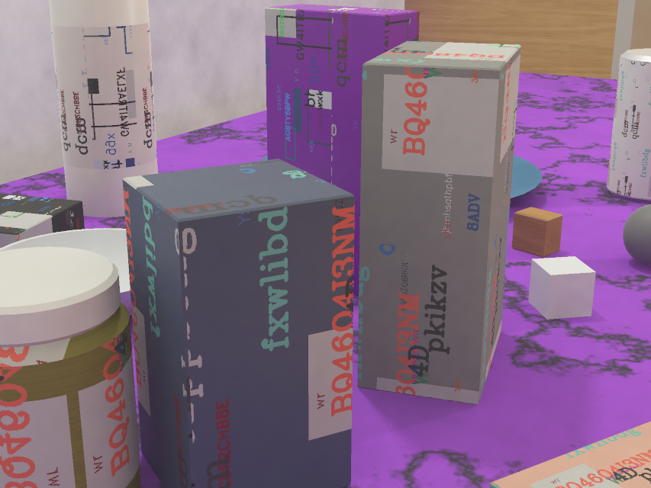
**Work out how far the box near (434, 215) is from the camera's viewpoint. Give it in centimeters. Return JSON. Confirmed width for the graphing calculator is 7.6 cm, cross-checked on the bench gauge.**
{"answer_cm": 42.6}

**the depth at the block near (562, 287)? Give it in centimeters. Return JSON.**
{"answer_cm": 54.4}

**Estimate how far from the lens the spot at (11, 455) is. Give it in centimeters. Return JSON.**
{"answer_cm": 32.3}

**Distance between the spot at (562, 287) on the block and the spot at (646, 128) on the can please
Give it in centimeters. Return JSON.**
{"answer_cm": 27.8}

